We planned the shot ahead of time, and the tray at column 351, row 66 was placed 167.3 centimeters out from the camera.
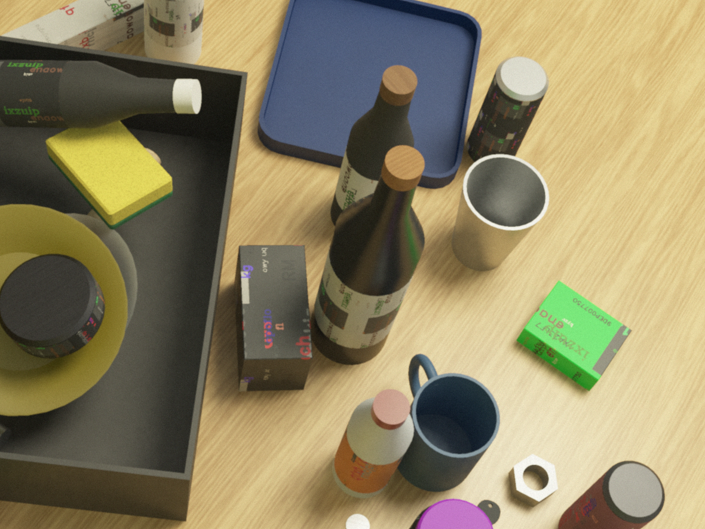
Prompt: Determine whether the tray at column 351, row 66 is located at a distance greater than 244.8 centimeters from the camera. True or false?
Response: false

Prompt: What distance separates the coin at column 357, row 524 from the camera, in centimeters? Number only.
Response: 137.9

